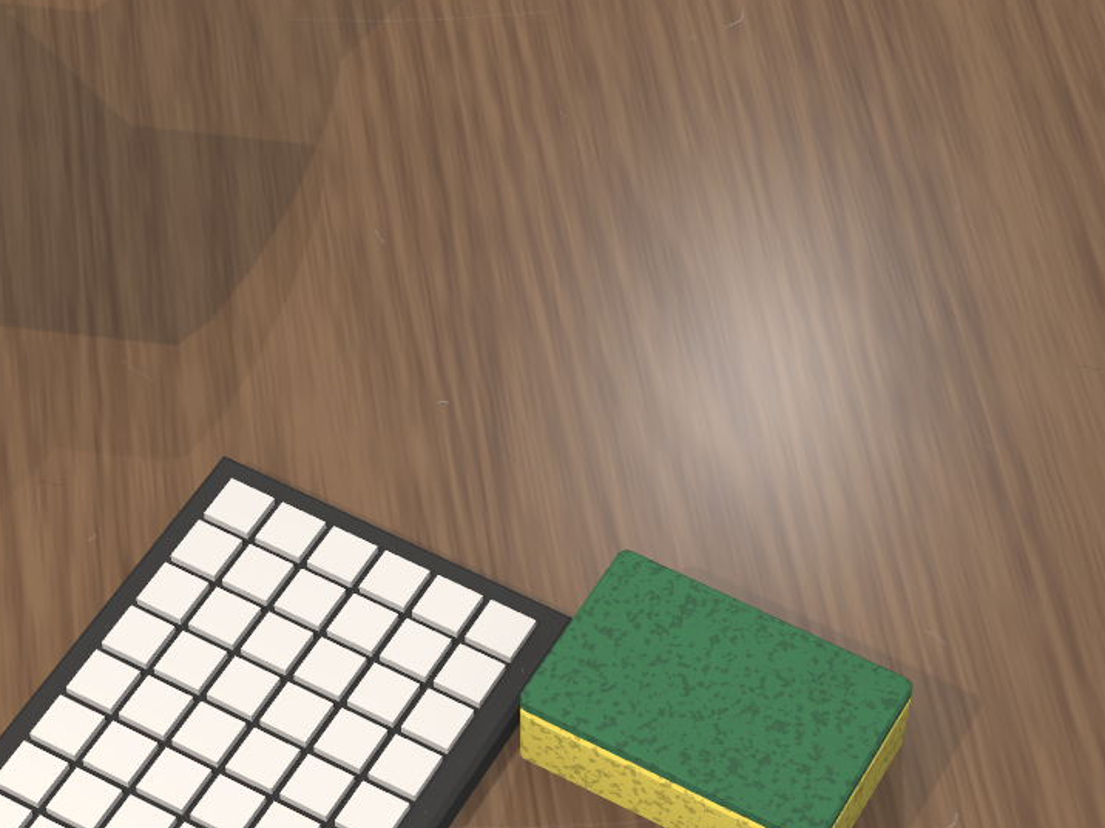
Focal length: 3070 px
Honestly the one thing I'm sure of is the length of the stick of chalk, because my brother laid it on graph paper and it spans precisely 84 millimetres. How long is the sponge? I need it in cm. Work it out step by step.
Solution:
Depth ≈ 91.1 cm
Edges: (557, 641), (870, 794)
Span in the image = √((870 - 557)² + (794 - 641)²) = 348 px
True span = depth · span in the image / focal length = 91.1 · 348 / 3070 = 10.3 cm
